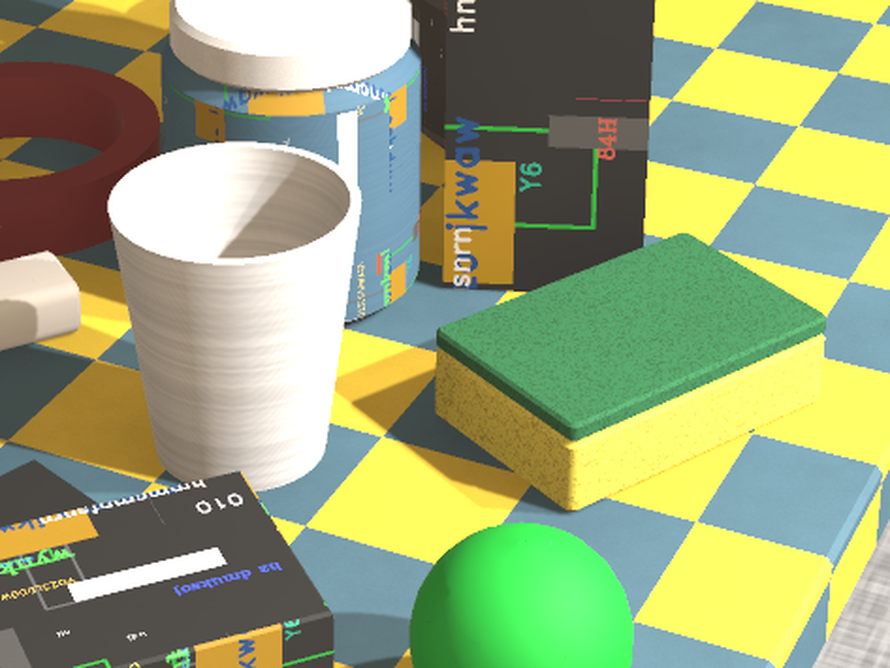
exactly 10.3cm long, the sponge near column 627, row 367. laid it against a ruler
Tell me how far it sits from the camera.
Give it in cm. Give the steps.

True size ≈ 10.3 cm (given)
Endpoints: (467, 435), (801, 301)
Size in the image = √((801 - 467)² + (435 - 301)²) = 360 px
Focal length ≈ 2670 px
Distance from the camera = focal length · true size / size in the image = 2670 · 10.3 / 360 = 76.4 cm
